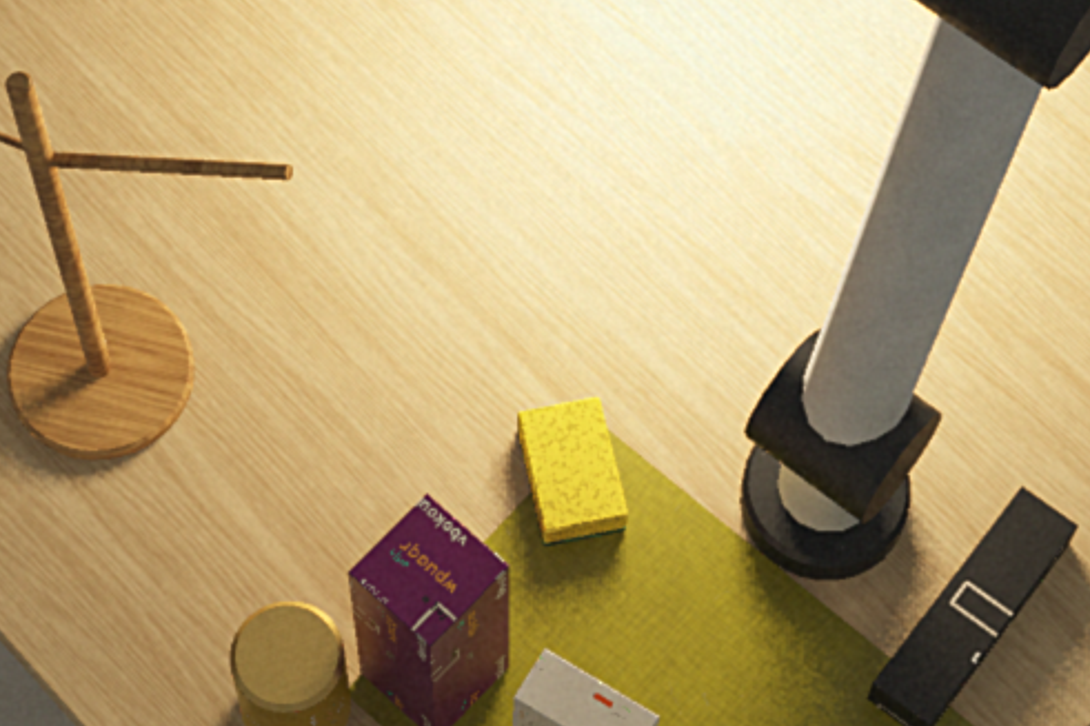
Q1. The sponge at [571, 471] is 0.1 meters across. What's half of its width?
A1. 0.05 meters

